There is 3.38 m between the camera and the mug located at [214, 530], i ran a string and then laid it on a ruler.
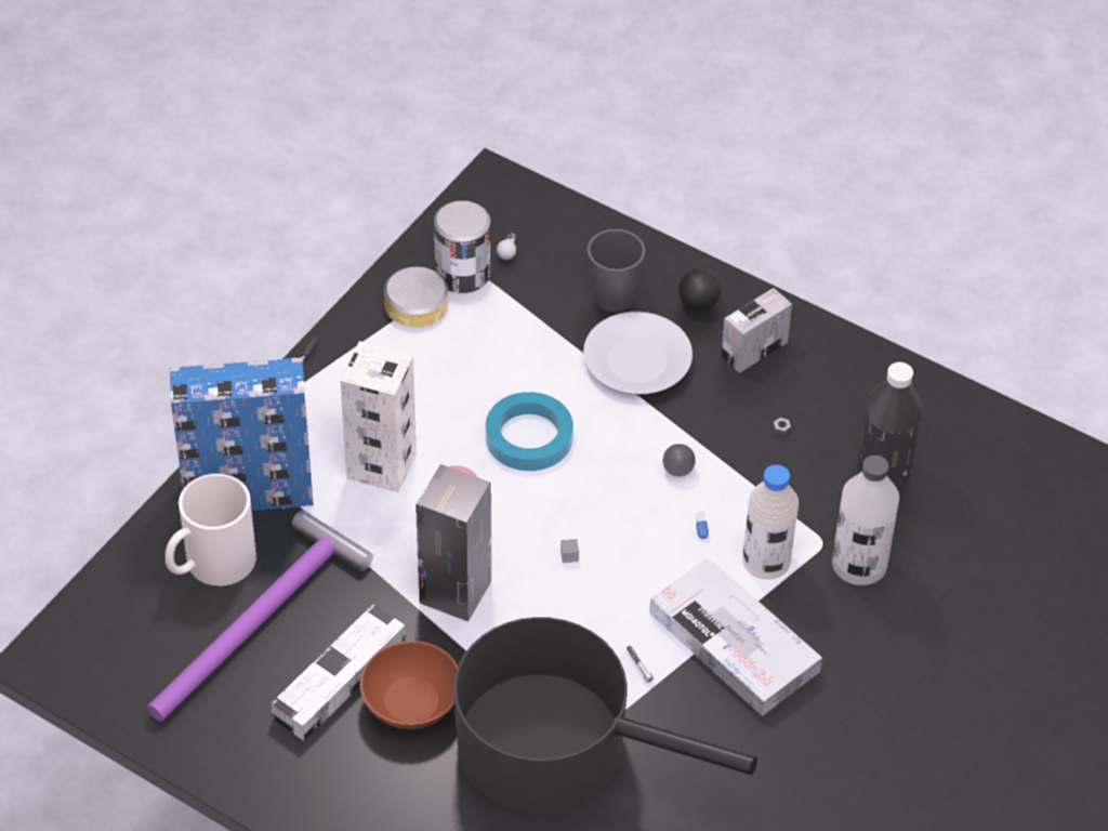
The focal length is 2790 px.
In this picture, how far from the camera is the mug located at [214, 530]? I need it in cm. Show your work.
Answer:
Depth ≈ 338.0 cm (given)
There's nothing to calculate: the depth is 338.0 cm.
